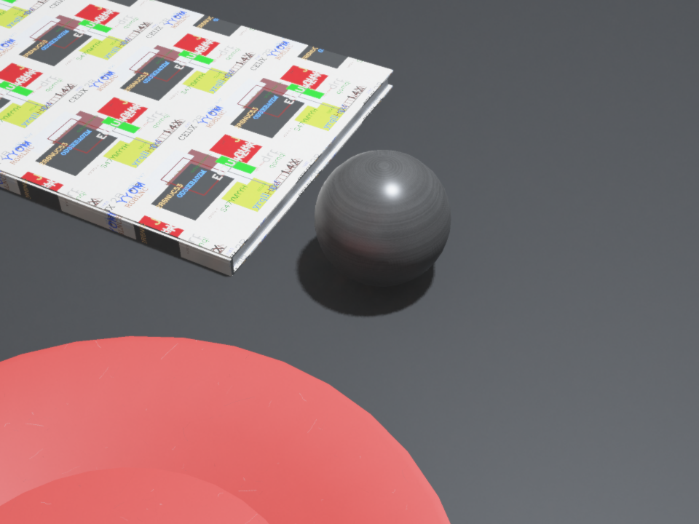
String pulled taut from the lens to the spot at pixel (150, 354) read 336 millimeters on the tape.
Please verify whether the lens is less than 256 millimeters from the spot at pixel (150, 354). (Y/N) N
